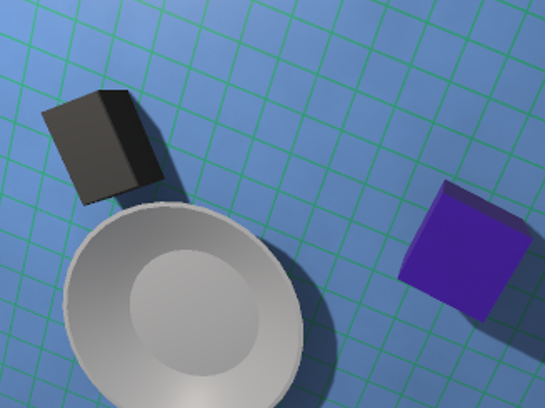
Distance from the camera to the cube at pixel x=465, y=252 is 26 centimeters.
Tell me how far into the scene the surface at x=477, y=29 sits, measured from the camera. 28.5 centimeters
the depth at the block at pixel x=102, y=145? 31.5 centimeters
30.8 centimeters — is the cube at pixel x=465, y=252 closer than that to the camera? yes
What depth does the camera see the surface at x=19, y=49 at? 35.1 centimeters
